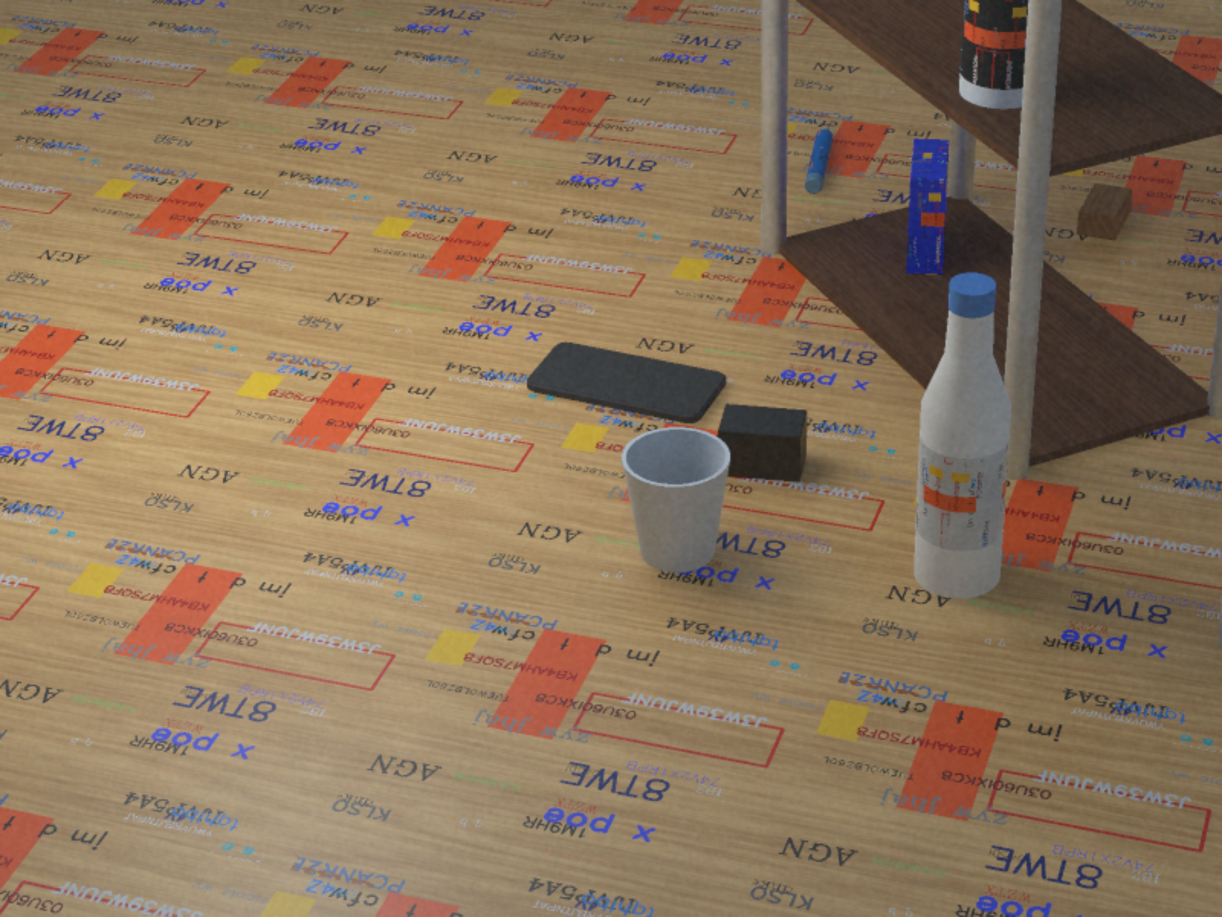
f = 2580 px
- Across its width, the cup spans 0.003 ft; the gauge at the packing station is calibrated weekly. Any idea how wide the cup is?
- 0.003 ft can't be right. It looks like about 0.2 ft.
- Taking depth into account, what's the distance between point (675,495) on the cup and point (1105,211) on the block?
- 2 ft
